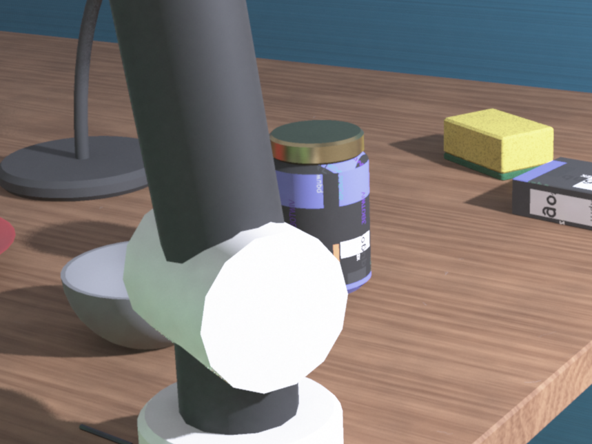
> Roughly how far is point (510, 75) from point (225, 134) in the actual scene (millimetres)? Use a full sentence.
A straight line from point (510, 75) to point (225, 134) would be 920 mm long.
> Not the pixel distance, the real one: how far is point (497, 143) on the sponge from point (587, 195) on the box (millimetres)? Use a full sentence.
Going straight from point (497, 143) on the sponge to point (587, 195) on the box covers 145 mm.
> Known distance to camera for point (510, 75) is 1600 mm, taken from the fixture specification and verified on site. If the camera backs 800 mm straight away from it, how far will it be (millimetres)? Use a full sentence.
That would be 2400 mm.
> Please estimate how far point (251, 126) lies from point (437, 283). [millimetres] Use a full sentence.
The Euclidean distance from point (251, 126) to point (437, 283) measures 369 mm.
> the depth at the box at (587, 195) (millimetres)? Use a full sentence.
The distance from the camera to the box at (587, 195) is 1136 mm.
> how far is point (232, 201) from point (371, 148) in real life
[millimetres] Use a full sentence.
From point (371, 148) to point (232, 201) it is 682 mm.
